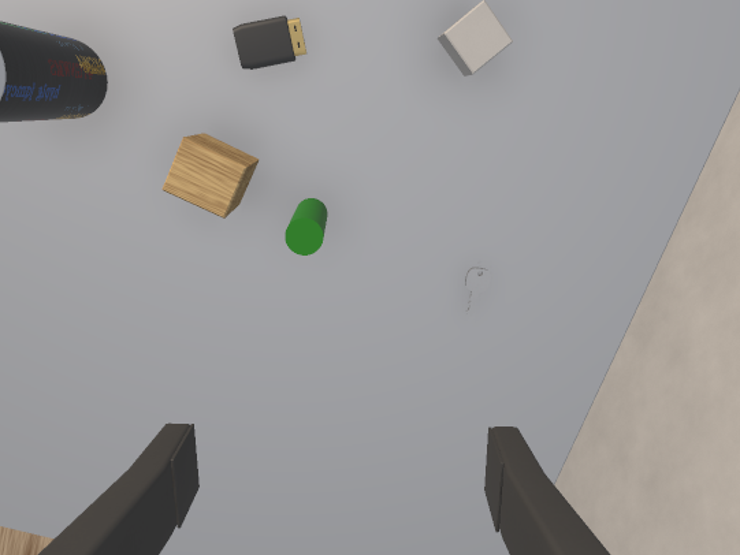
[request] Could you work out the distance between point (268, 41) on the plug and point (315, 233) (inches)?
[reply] 5.4
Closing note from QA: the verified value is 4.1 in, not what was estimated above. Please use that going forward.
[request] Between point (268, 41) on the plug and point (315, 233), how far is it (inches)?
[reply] 4.1
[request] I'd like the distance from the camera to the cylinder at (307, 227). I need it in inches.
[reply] 10.6
